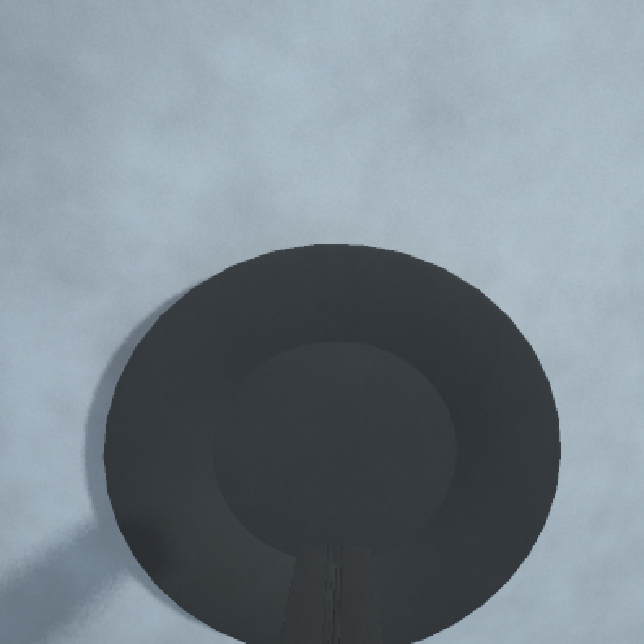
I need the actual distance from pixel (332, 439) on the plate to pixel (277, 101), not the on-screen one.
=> 13.2 centimeters
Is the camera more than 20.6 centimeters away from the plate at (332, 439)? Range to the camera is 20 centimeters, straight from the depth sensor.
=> no
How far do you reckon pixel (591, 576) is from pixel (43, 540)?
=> 23.8 centimeters
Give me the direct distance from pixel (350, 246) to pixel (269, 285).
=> 3.1 centimeters
